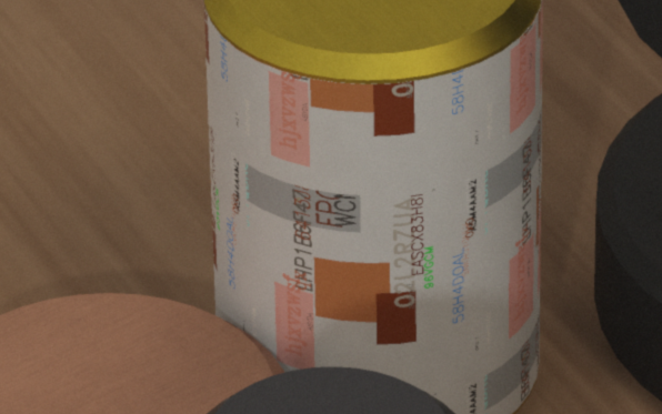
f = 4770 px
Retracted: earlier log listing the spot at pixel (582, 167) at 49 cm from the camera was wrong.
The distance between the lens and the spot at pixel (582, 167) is 117.1 cm.
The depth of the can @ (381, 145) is 102.1 cm.
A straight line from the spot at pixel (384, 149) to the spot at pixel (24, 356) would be 9.6 cm long.
